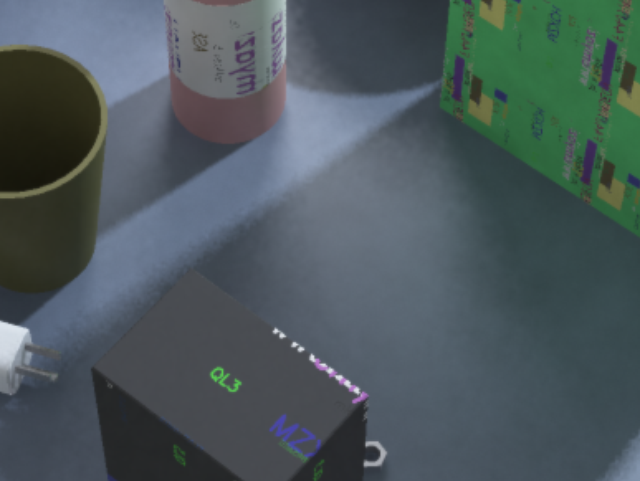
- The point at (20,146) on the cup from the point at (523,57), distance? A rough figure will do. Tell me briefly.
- Close to 10 inches.
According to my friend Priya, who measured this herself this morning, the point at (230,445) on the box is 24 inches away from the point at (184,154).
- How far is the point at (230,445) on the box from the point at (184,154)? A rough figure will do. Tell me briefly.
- Straight line: 24 inches.
